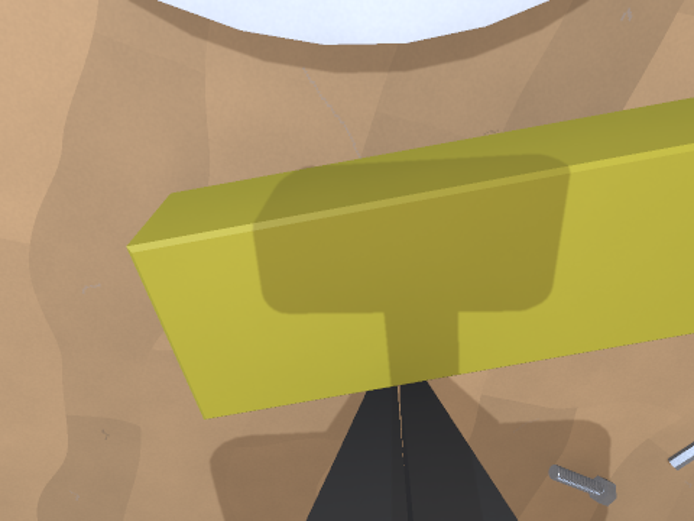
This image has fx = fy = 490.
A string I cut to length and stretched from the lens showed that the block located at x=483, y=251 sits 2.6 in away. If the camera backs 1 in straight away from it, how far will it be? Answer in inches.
3.6 in
